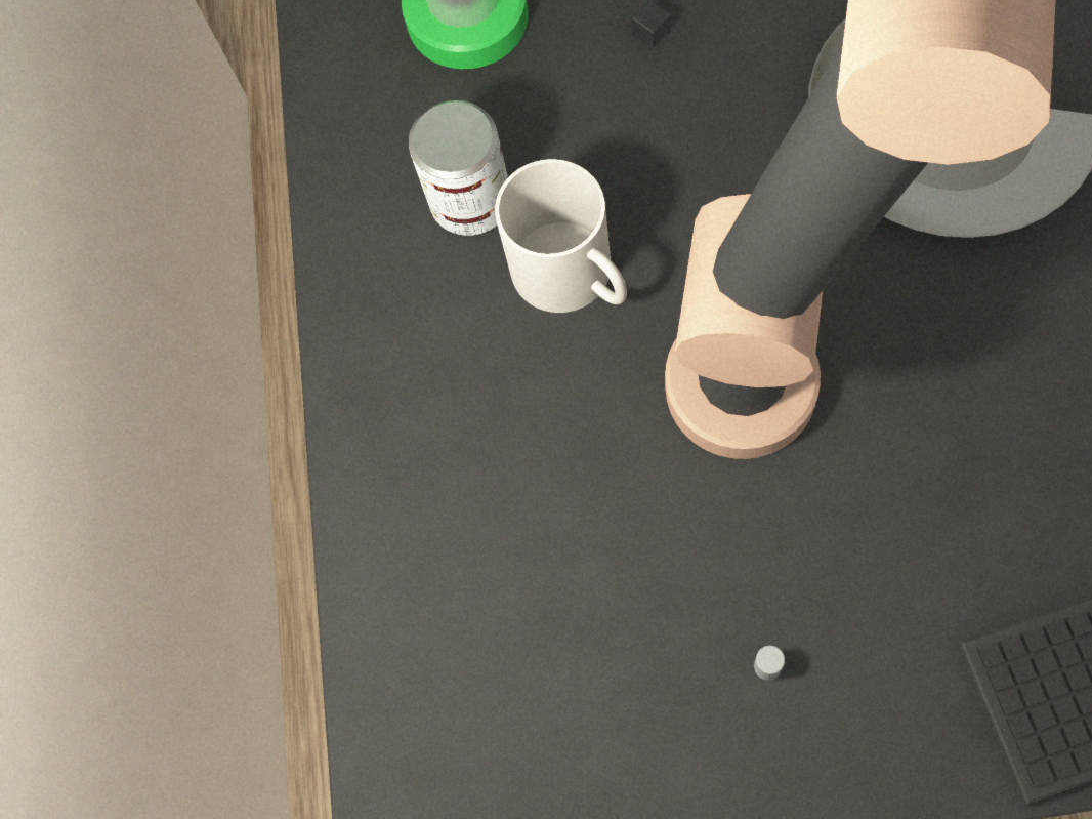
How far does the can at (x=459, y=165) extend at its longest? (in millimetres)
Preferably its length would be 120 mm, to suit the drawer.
around 121 mm
